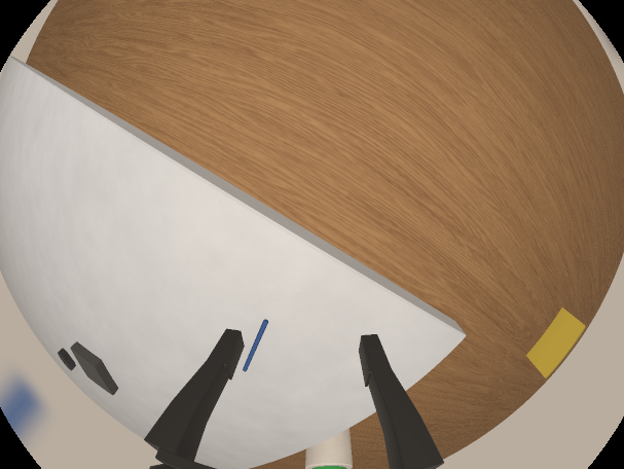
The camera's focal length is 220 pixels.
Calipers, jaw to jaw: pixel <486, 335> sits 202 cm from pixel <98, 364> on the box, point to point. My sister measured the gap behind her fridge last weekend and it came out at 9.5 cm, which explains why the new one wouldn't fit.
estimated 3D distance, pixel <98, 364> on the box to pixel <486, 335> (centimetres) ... 202
